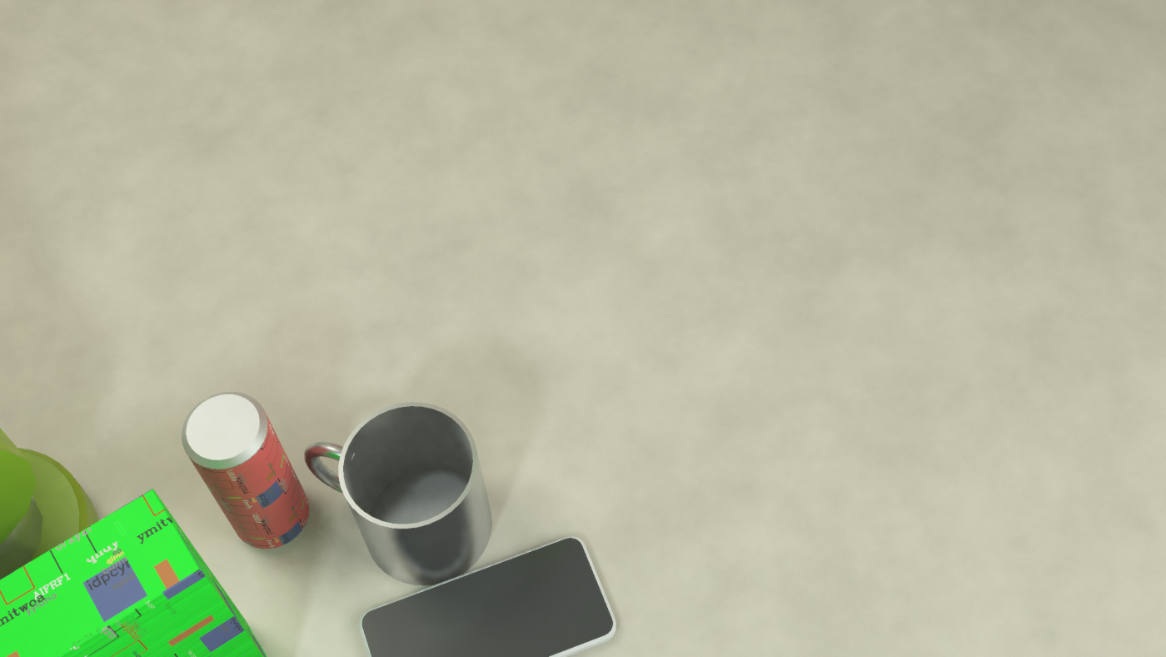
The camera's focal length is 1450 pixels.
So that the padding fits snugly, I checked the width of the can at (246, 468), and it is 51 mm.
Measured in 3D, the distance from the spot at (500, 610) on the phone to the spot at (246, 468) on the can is 192 mm.
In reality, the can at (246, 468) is 51 mm wide.
